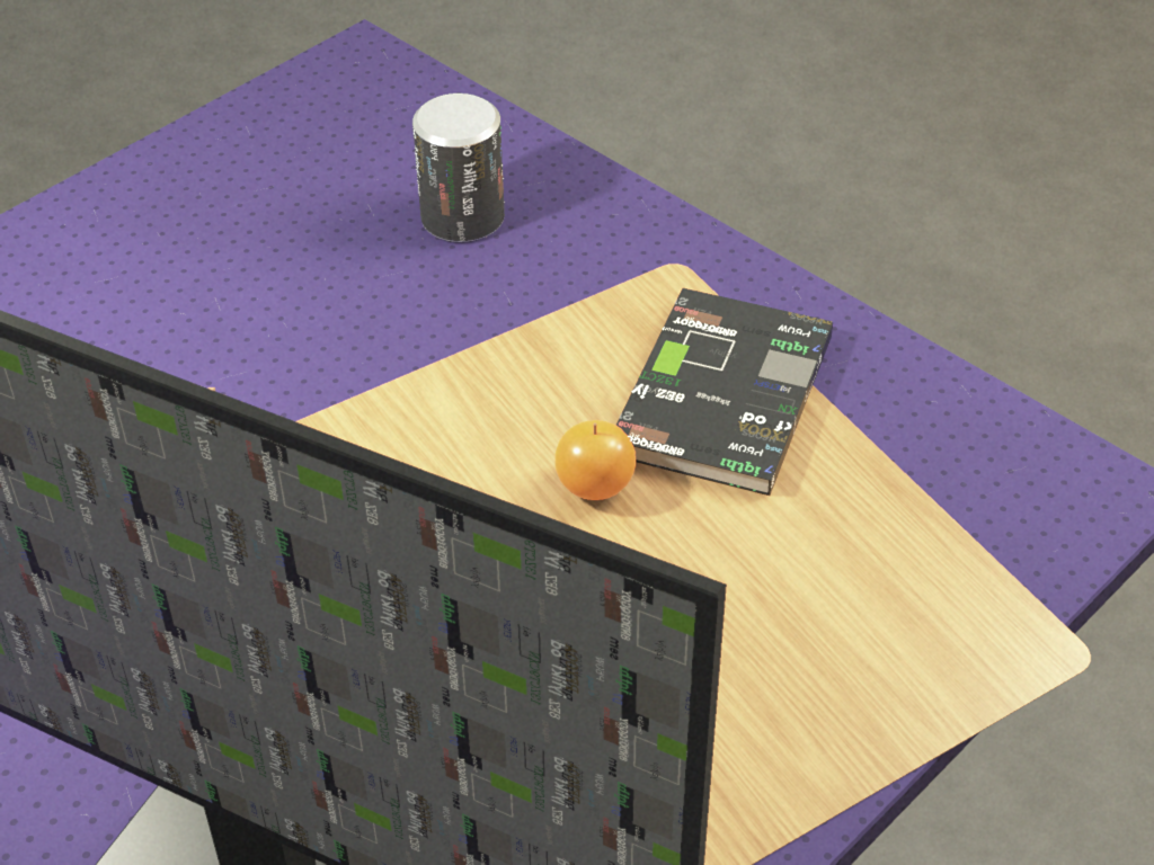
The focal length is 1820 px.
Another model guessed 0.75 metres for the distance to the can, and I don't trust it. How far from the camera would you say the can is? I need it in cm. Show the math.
True span ≈ 12.7 cm
Endpoints: (454, 93), (465, 242)
Span in the image = √((465 − 454)² + (242 − 93)²) = 149 px
Depth = focal length × true span ÷ span in the image = 1820 × 12.7 ÷ 149 = 155.1 cm
